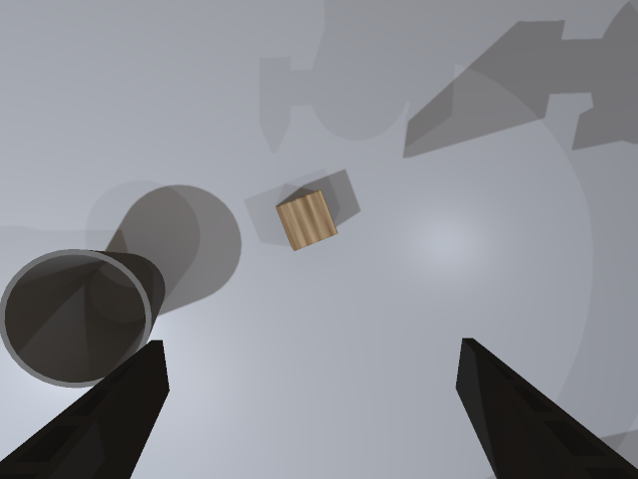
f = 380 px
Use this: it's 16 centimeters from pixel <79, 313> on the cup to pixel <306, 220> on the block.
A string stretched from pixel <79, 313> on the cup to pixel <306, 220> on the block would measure 16 centimeters.
